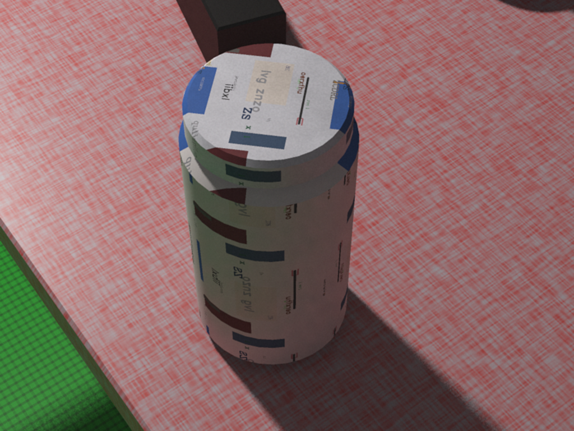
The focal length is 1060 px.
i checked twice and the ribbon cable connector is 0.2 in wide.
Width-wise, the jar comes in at 2.6 in.
